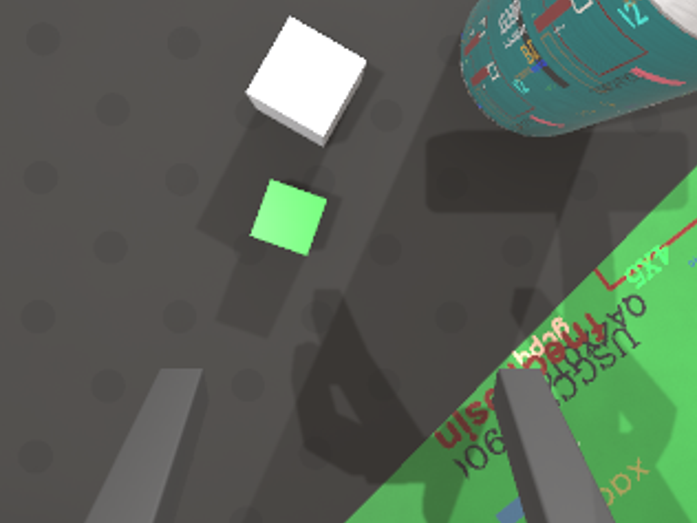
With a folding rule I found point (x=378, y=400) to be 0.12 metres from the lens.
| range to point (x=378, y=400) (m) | 0.12 |
